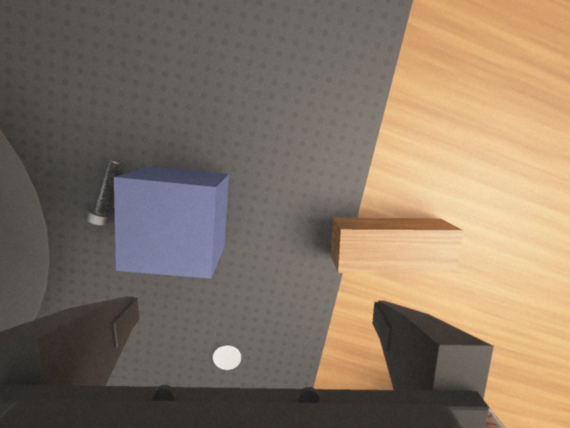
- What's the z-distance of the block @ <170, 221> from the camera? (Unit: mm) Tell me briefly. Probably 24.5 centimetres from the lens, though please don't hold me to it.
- Measured from the camera, the block @ <170, 221> is 193 mm away.
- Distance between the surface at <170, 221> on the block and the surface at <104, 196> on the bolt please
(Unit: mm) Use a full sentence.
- The vector from the surface at <170, 221> on the block to the surface at <104, 196> on the bolt has a length of 77 mm.
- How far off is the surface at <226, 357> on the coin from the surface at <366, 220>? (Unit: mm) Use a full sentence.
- The Euclidean distance from the surface at <226, 357> on the coin to the surface at <366, 220> measures 166 mm.
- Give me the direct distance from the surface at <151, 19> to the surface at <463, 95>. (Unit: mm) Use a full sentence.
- The surface at <151, 19> and the surface at <463, 95> are 223 mm apart.
